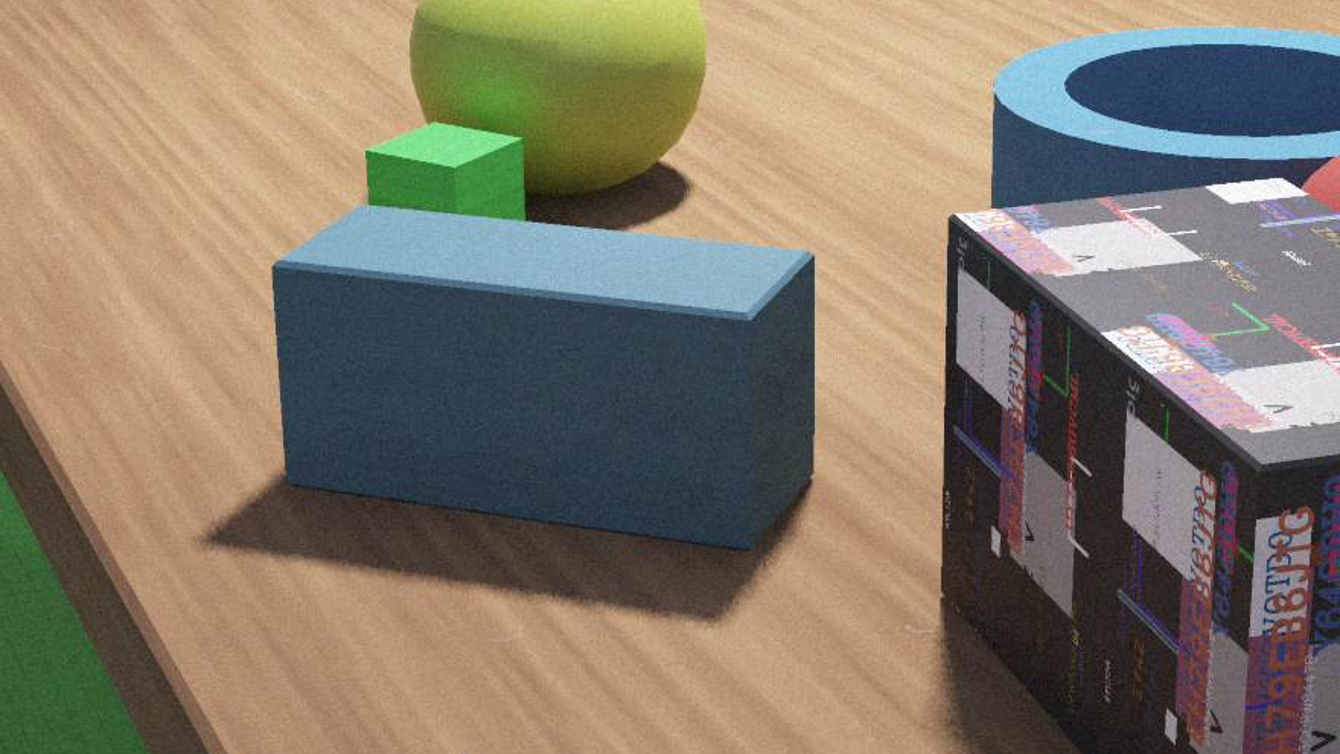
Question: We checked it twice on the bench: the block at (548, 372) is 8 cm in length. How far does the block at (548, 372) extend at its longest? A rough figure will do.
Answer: 8 cm

